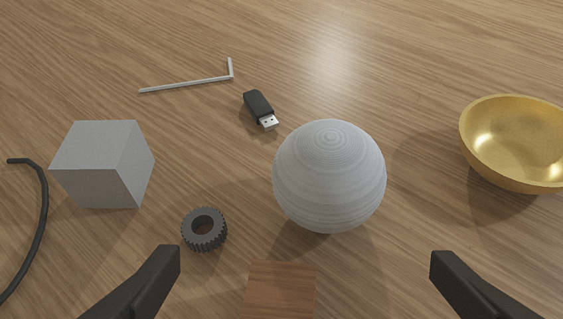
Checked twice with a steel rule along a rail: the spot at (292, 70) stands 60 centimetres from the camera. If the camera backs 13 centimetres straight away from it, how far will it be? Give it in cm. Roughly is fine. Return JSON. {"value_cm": 73}
